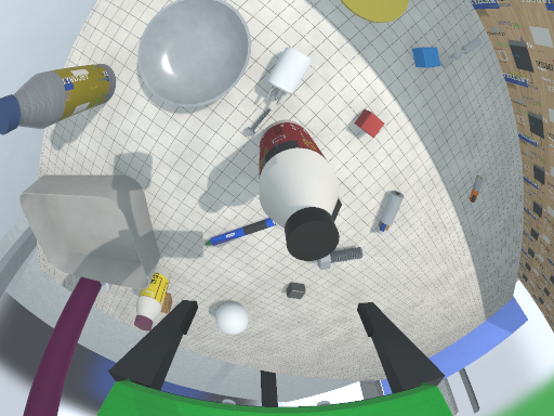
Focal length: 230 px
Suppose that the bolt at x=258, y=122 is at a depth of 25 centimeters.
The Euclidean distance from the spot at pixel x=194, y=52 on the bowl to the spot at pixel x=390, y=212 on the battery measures 34 centimeters.
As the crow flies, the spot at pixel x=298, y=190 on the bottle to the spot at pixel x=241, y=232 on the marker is 20 centimeters.
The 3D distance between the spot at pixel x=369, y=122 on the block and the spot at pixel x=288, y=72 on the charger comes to 11 centimeters.
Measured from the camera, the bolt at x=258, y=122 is 25 centimeters away.
